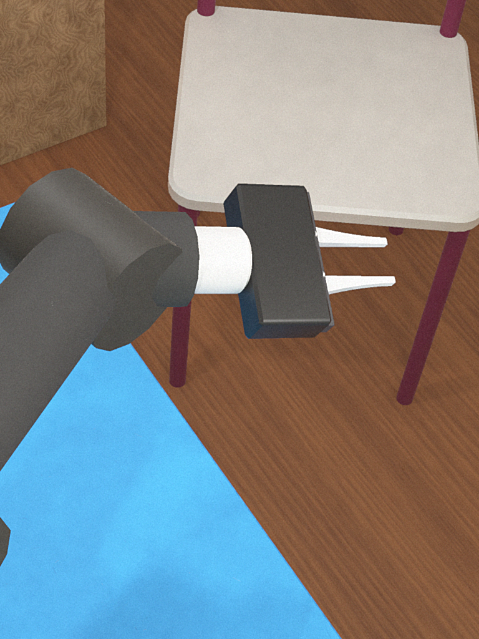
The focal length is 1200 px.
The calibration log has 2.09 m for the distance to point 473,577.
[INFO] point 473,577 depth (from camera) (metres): 2.09
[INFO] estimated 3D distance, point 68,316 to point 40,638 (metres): 0.44
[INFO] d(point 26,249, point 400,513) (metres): 1.34
